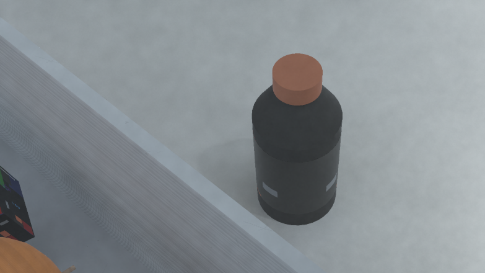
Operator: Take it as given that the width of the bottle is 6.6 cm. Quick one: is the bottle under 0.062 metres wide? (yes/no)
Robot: no
